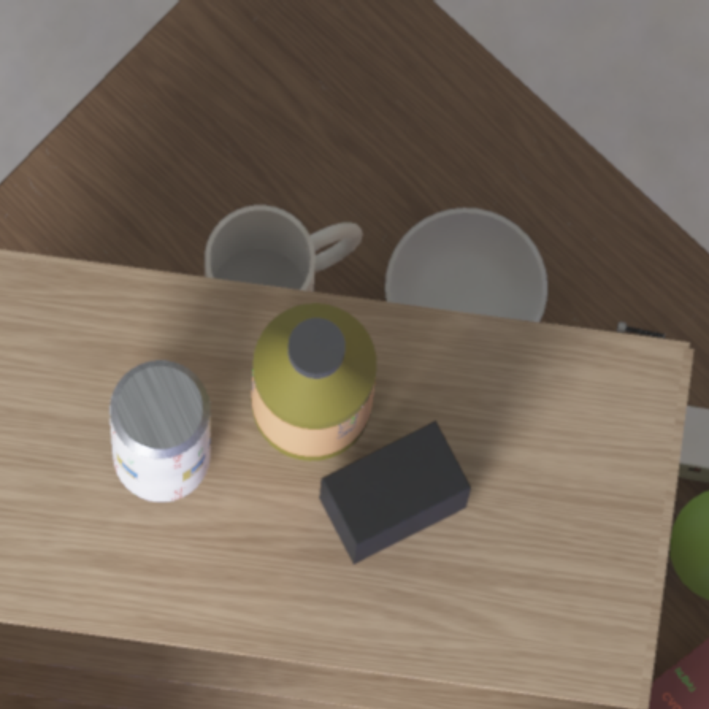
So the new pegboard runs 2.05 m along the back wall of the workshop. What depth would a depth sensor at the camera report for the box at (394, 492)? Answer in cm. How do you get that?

Real span ≈ 4.9 cm
Endpoints: (374, 451), (414, 532)
Span in the image = √((414 - 374)² + (532 - 451)²) = 90 px
Focal length ≈ 5970 px
Depth = focal length × real span / span in the image = 5970 × 4.9 / 90 = 325.0 cm
